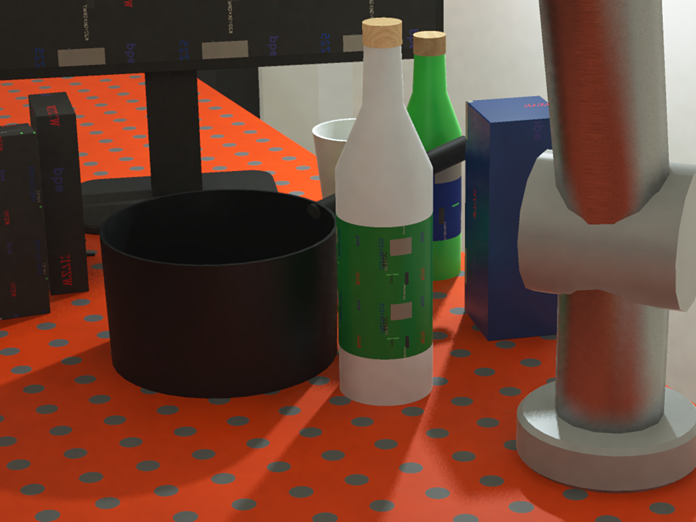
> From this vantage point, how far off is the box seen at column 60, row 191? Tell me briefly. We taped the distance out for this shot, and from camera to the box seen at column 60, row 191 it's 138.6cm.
It's 138.6cm.
